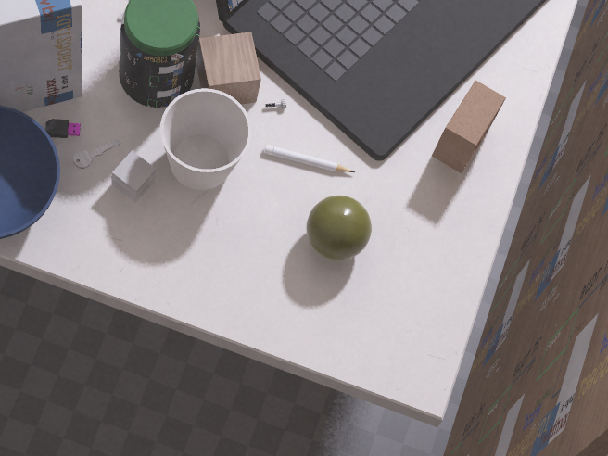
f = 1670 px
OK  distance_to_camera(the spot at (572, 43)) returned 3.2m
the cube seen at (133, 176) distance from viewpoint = 1.9m.
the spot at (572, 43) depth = 3.2m.
